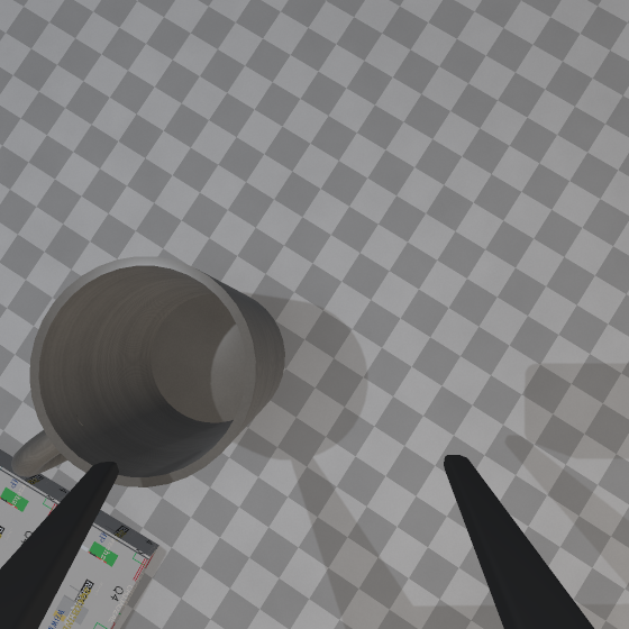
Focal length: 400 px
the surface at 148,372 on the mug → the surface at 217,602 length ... 12 cm
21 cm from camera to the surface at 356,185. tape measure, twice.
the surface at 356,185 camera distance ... 21 cm
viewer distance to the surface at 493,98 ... 21 cm
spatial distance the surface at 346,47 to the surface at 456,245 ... 12 cm
